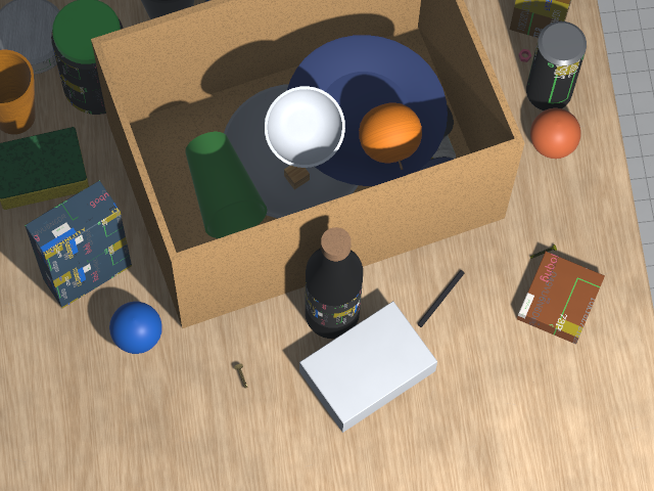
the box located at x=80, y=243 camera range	2.2 m
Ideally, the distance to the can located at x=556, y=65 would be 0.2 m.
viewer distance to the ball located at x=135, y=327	2.3 m
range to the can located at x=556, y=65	2.3 m
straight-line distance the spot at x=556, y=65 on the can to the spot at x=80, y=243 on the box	0.5 m
